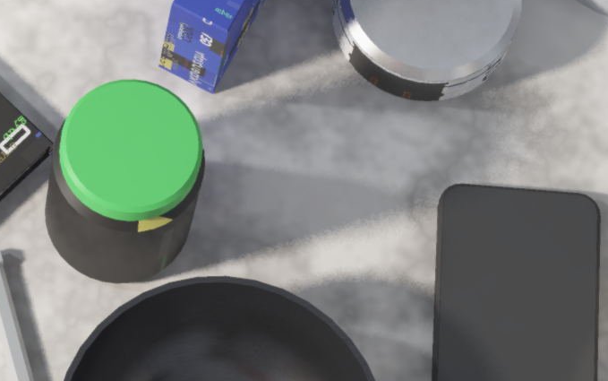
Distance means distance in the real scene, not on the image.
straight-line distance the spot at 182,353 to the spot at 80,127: 0.4 feet
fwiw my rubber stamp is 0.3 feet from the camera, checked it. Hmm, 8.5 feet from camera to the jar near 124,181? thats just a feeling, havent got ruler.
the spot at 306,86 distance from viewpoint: 5.7 feet
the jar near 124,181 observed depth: 5.3 feet
